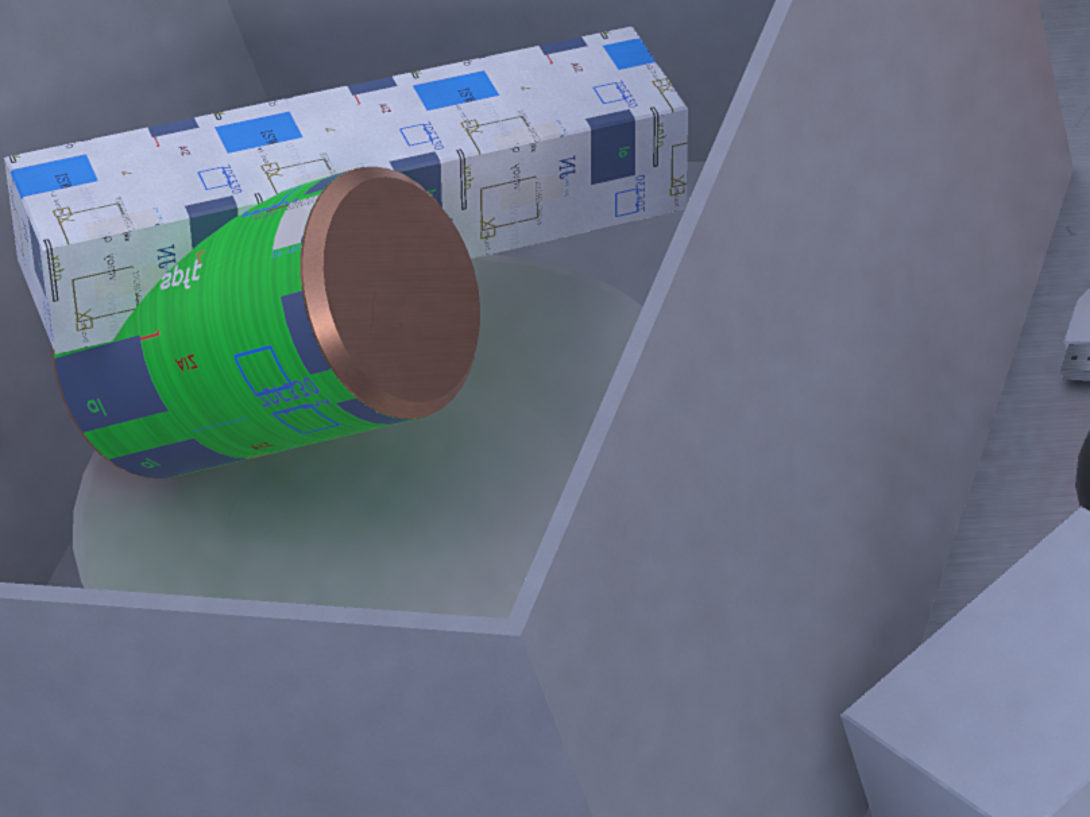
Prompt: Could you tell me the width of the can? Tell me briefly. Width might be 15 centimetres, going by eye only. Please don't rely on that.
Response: The width of the can is 7 centimetres.

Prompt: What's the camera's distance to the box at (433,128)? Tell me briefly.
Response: Seen from the camera, the box at (433,128) lies at a depth of 102 centimetres.

